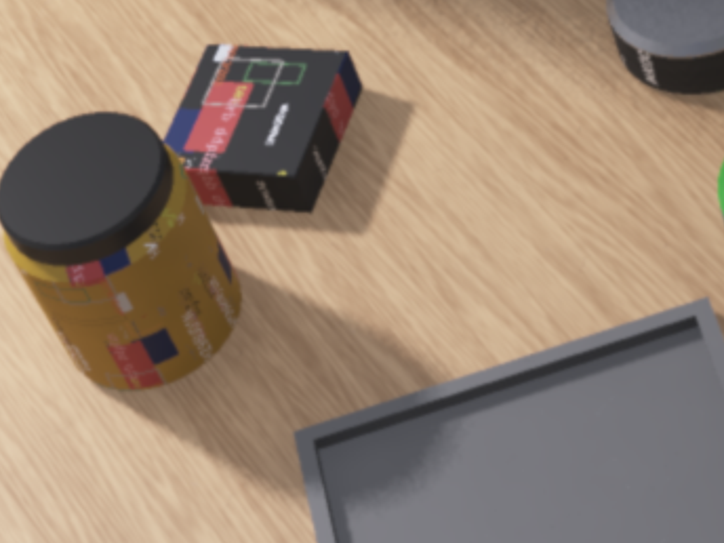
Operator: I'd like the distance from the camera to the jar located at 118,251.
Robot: about 44.3 in
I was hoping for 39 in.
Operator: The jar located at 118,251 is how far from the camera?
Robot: about 44.3 in
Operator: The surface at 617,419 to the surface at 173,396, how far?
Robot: about 8.2 in
